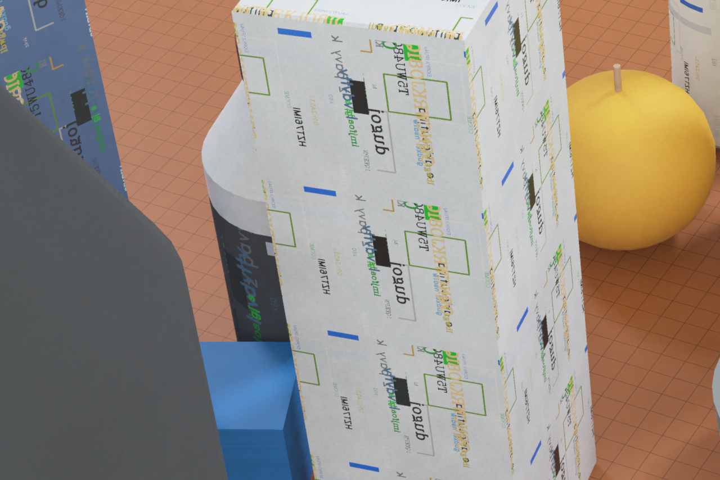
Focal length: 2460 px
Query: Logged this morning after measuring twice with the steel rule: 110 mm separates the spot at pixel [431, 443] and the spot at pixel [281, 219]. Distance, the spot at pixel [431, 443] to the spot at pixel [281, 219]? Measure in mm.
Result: 110 mm
